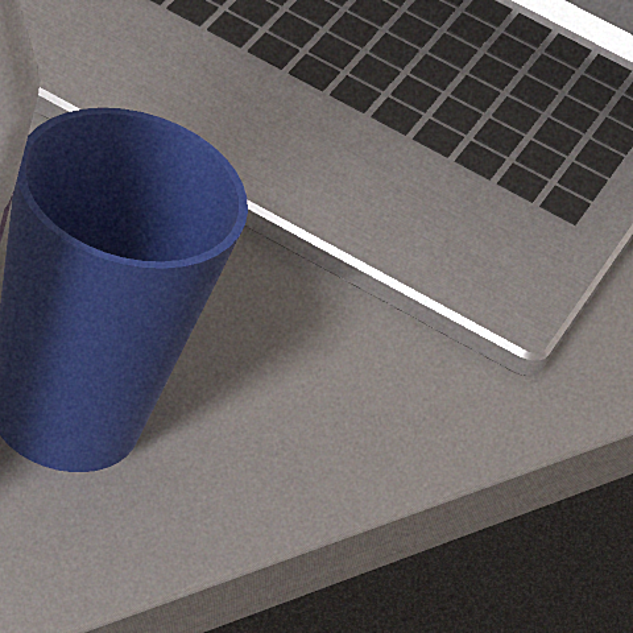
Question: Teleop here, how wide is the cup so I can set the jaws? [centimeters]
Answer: 6.5 centimetres

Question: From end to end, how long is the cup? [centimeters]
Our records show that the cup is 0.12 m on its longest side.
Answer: 12 centimetres

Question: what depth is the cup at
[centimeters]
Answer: 84.8 centimetres

